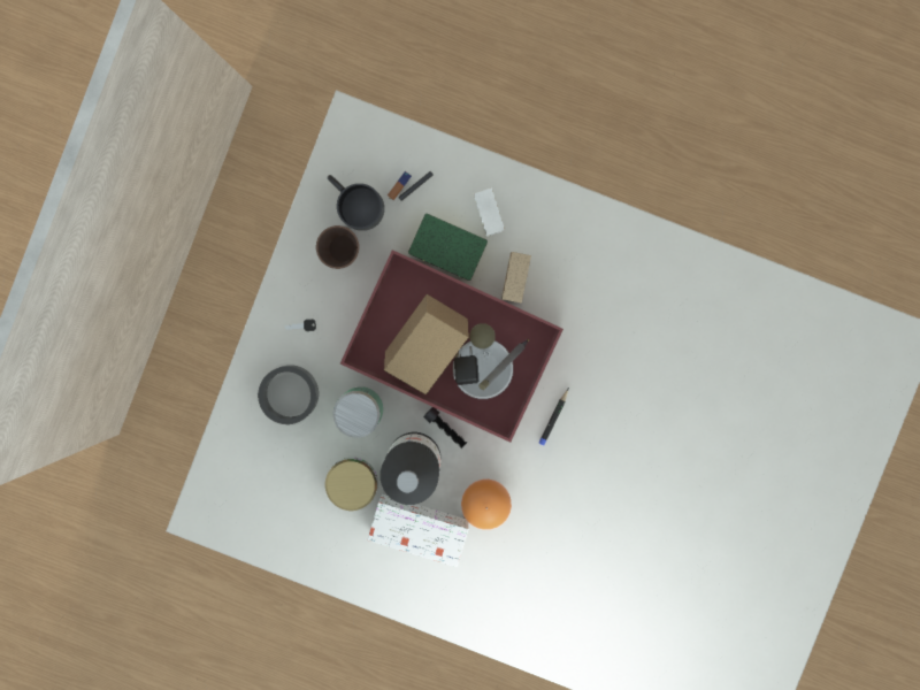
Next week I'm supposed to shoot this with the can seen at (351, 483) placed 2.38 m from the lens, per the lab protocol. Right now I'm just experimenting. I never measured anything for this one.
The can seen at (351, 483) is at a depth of 2.52 m.
